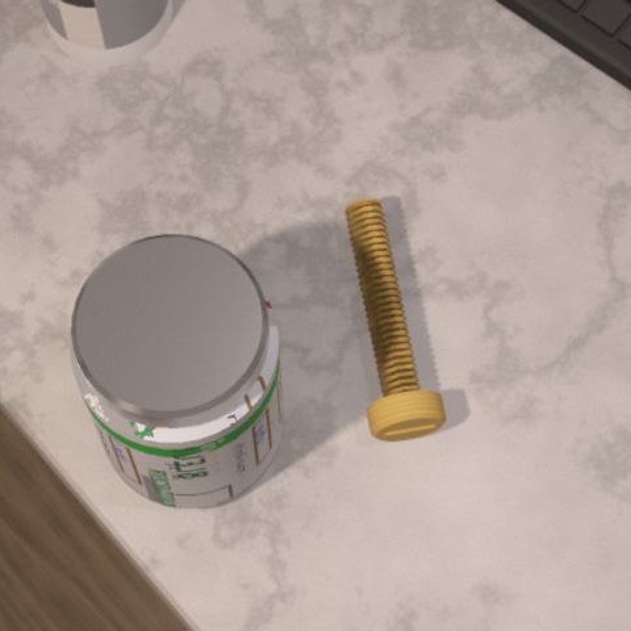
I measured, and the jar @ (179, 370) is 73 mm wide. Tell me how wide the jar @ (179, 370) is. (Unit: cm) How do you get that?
Real span = 7.3 cm (given)
There's nothing to calculate: the width is 7.3 cm.
